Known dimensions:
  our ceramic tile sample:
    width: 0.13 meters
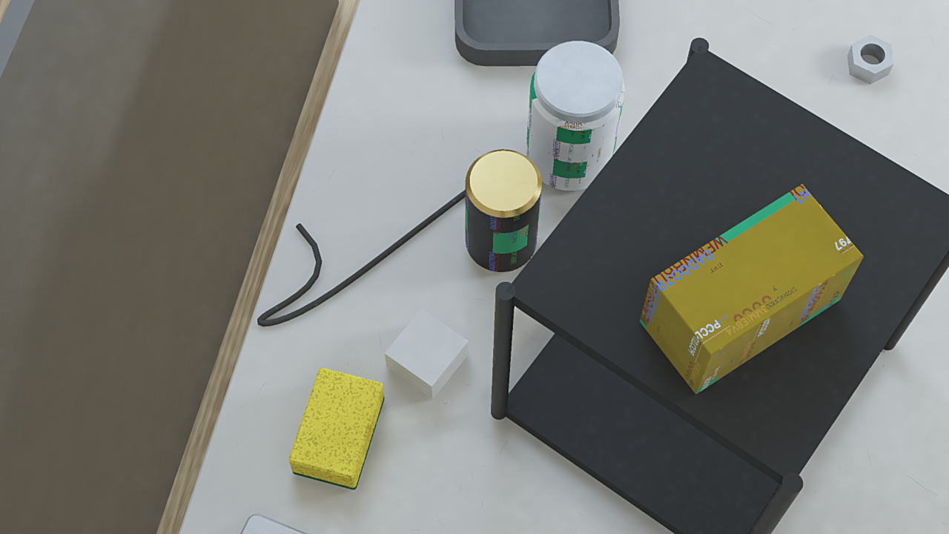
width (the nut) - 0.04 meters
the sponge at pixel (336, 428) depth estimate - 1.32 meters
